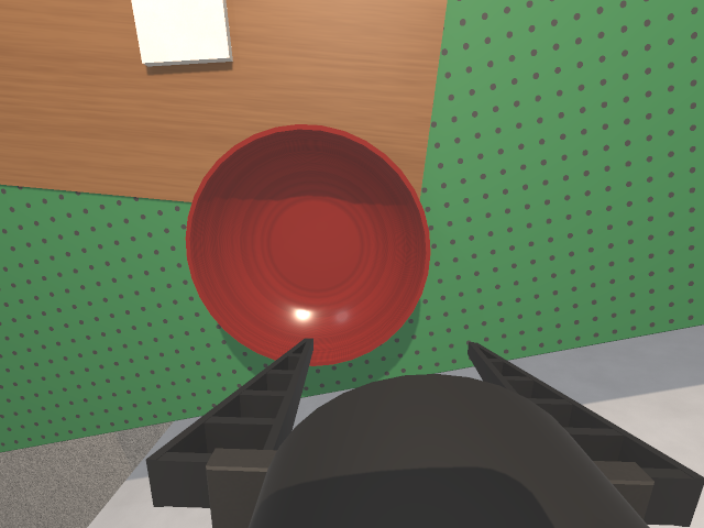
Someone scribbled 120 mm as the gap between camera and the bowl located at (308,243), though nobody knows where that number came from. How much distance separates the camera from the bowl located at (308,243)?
Approximately 248 mm
